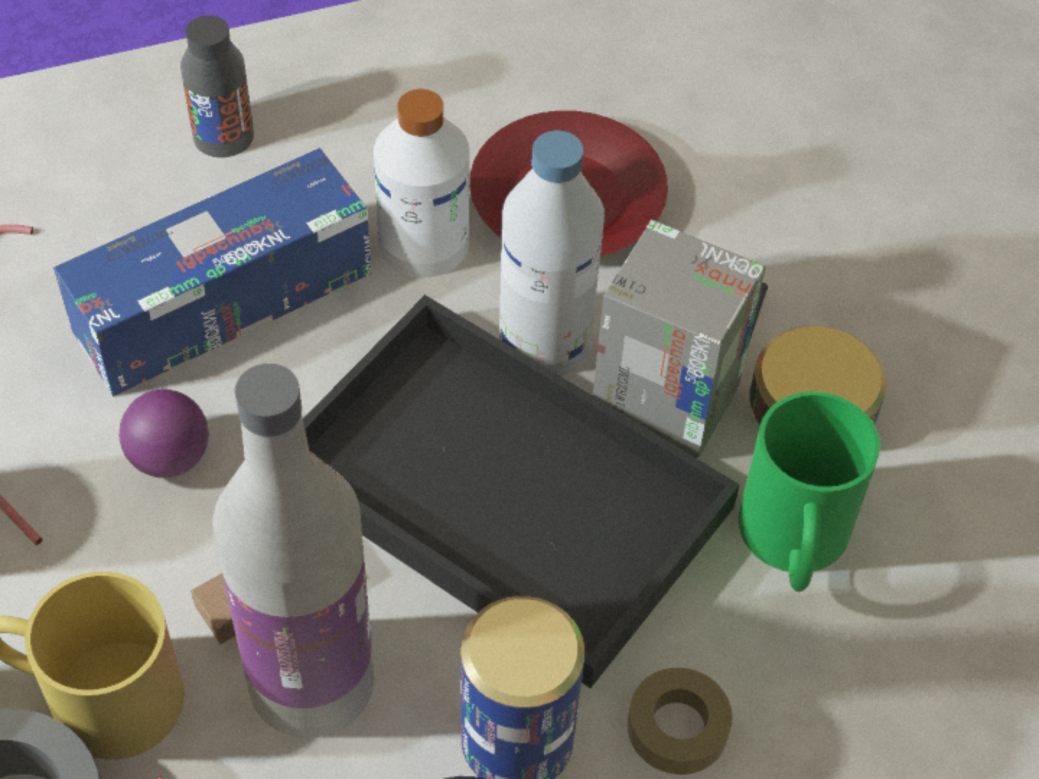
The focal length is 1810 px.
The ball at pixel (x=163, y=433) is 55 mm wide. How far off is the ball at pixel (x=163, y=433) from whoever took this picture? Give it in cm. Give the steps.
True size = 5.5 cm (from the question)
Endpoints: (119, 434), (208, 434)
Apparent size = 208 - 119 = 89 px
Depth = focal length · true size / apparent size = 1810 · 5.5 / 89 = 111.9 cm
